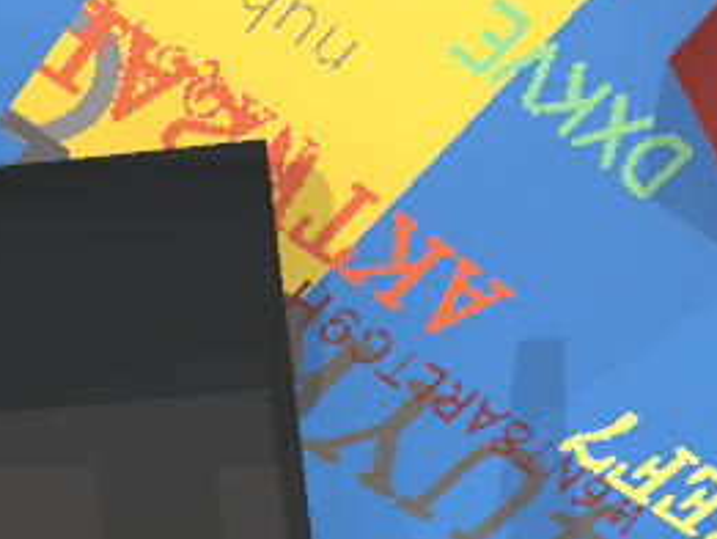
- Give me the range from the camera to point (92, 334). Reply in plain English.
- The range from the camera to point (92, 334) is 211 mm.
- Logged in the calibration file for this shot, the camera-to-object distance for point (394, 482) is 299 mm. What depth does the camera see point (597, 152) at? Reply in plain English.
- Point (597, 152) has a depth from the camera of 263 mm.
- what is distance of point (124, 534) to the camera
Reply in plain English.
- The depth at point (124, 534) is 209 mm.
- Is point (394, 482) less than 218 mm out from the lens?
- Nope
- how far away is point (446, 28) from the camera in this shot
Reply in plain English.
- The distance between the lens and point (446, 28) is 249 mm.
